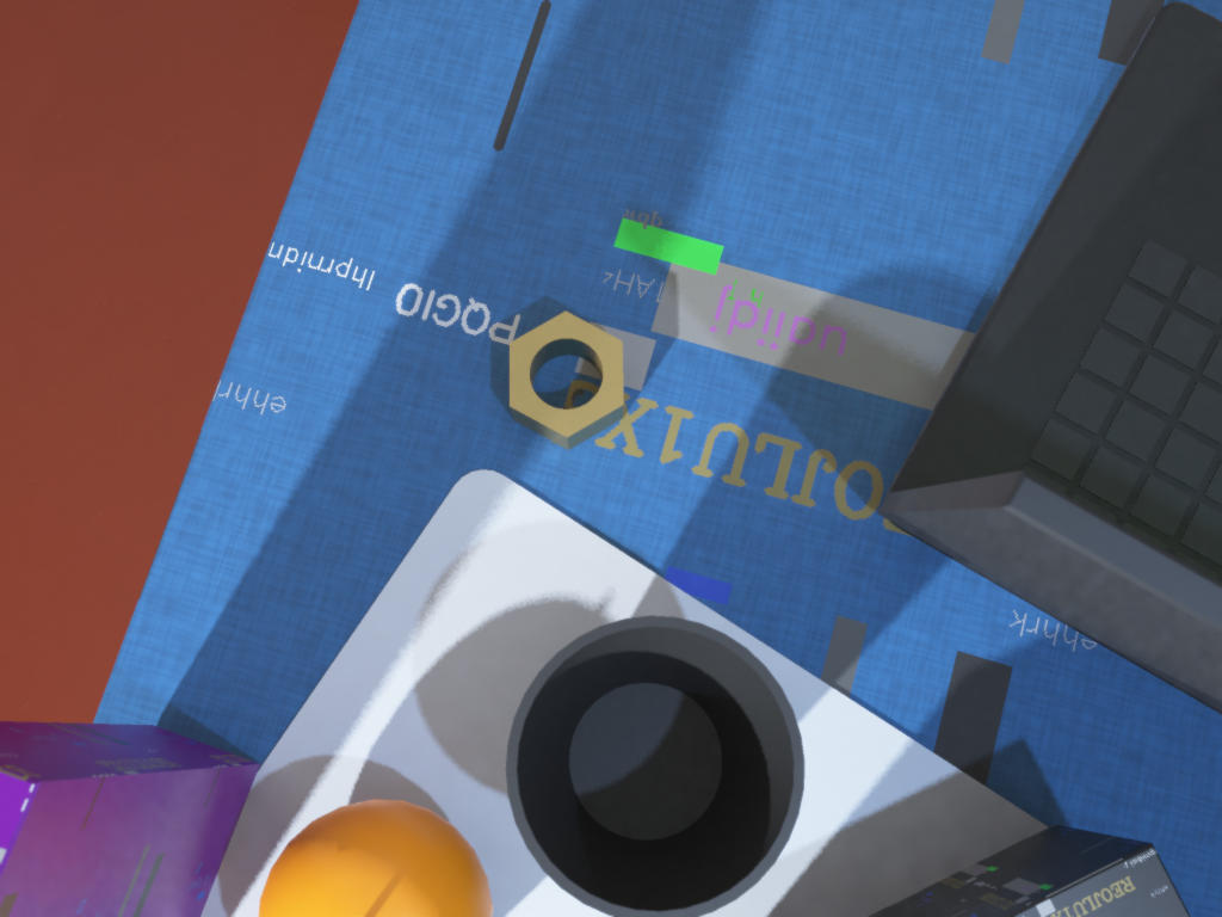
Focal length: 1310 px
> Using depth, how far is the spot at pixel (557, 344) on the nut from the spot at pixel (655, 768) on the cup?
Roughly 5.8 inches.
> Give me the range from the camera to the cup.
Roughly 17 inches.
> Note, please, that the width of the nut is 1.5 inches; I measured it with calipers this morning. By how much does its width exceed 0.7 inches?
0.8 inches.
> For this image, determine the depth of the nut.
Roughly 17.9 inches.
